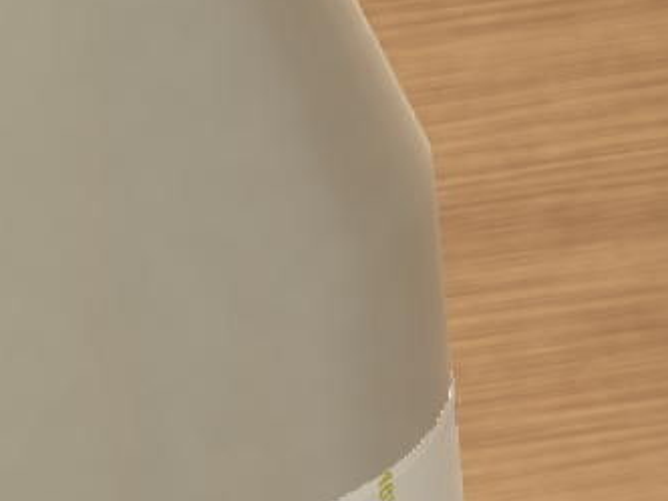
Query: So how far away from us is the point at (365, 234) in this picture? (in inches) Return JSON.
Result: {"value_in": 15.8}
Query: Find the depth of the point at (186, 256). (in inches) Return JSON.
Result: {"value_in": 15.4}
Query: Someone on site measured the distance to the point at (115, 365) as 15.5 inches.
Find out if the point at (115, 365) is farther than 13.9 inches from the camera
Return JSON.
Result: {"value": true}
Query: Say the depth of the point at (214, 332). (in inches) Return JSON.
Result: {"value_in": 15.5}
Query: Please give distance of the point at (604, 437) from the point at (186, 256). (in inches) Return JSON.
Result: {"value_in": 10.3}
